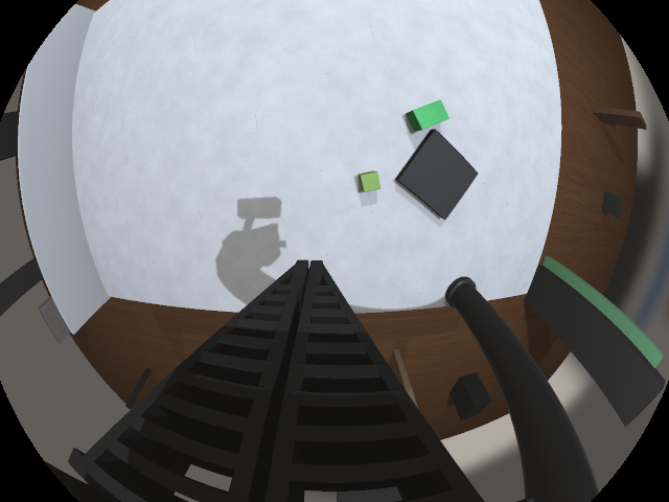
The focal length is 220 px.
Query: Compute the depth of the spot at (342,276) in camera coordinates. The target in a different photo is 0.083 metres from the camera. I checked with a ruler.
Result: About 0.493 metres
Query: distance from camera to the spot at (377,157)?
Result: About 0.391 metres
